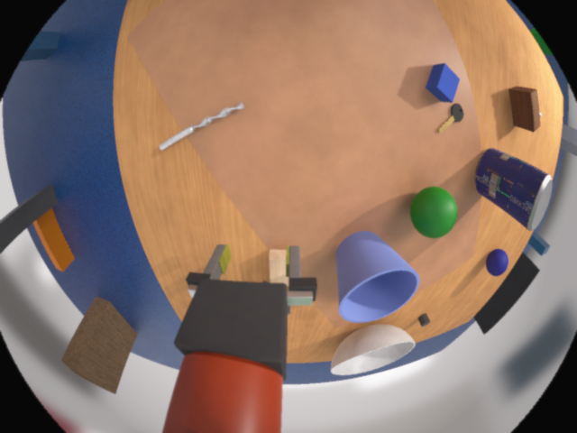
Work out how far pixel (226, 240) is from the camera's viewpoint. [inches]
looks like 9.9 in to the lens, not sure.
8.4
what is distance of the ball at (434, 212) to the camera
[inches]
5.8
